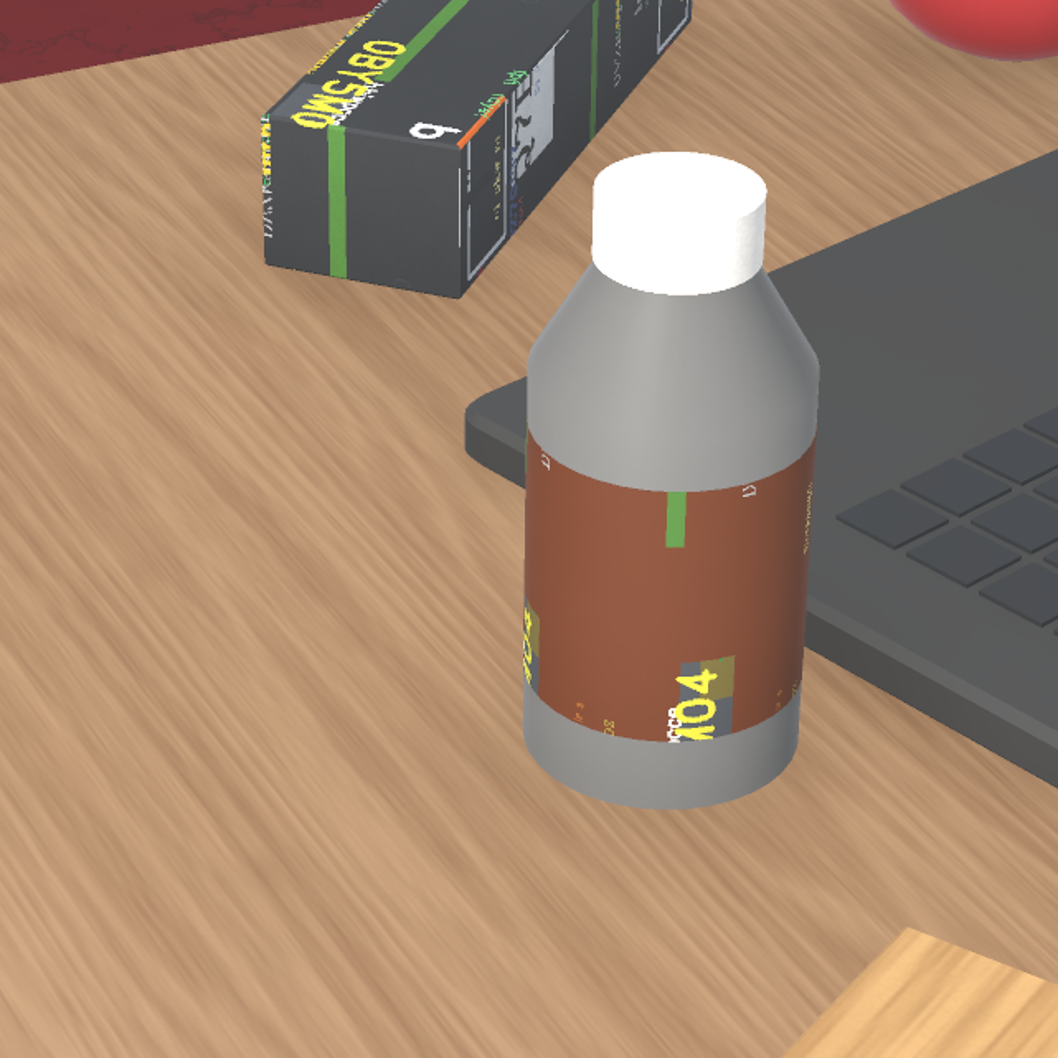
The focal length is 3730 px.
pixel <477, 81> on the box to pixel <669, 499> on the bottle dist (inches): 9.5
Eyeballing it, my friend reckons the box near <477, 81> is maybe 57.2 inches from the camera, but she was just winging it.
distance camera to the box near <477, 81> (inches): 34.1
